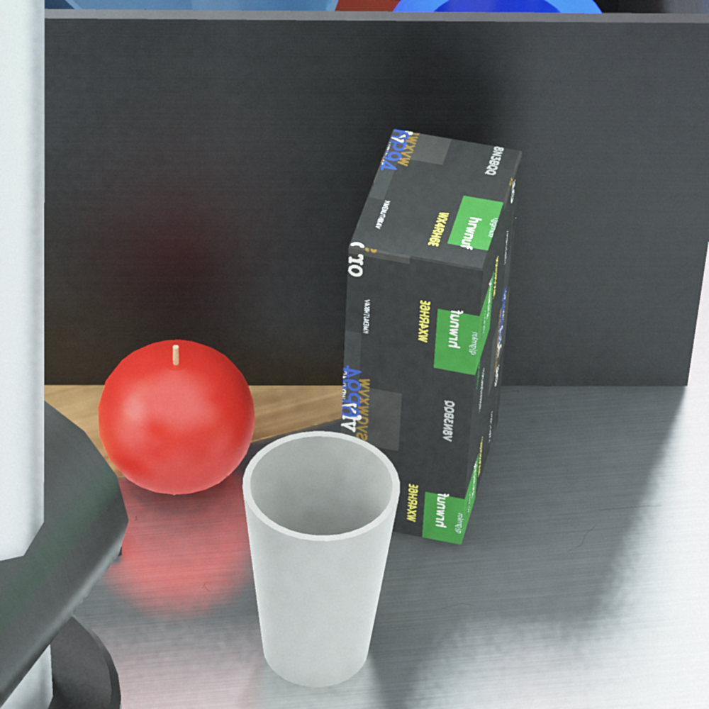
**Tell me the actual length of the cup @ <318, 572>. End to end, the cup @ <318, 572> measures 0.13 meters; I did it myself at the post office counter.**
0.13 meters.

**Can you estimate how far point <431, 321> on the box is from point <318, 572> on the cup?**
Straight line: 0.14 meters.

